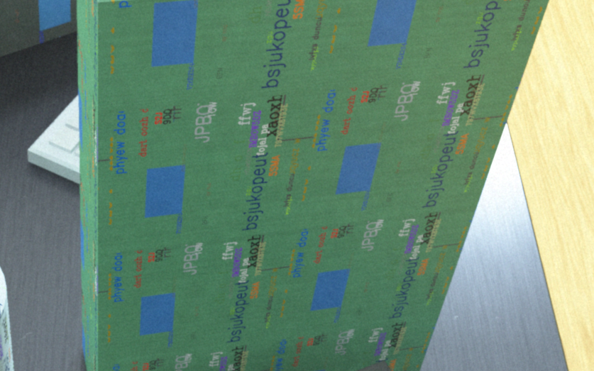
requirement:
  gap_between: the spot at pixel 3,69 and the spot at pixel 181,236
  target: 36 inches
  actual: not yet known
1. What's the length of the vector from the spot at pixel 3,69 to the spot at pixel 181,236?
~13 inches
